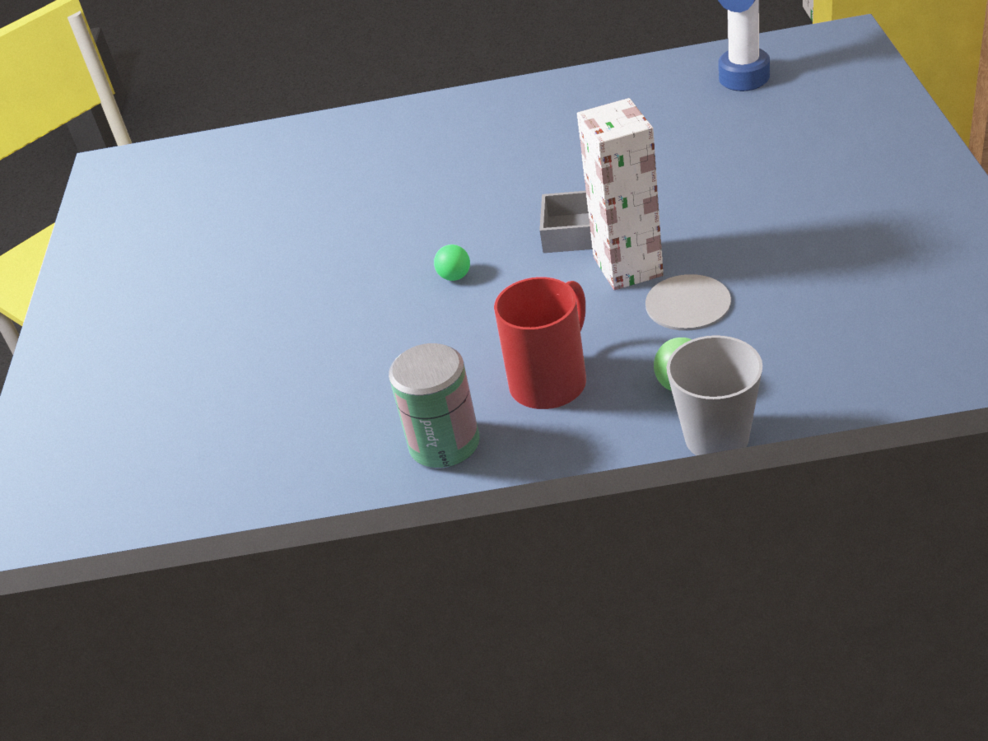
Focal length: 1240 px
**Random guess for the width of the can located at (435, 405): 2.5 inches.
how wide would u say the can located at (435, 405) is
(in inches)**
around 2.8 inches

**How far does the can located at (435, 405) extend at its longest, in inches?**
around 4.9 inches

